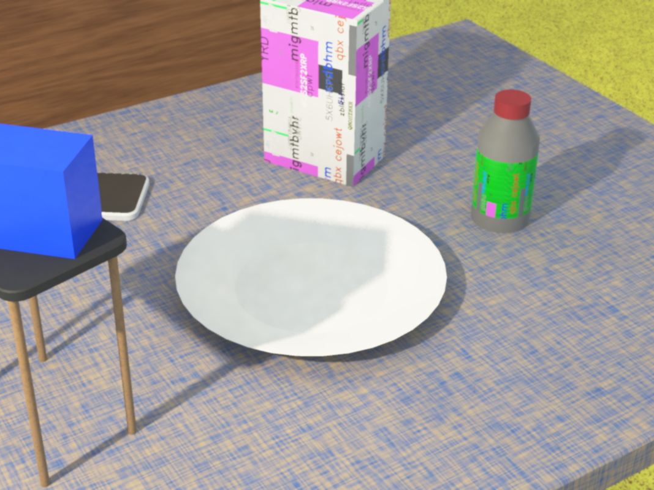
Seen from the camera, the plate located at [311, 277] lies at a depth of 96 cm.
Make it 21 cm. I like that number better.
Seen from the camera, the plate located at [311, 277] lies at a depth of 96 cm.
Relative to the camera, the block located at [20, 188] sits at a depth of 68 cm.
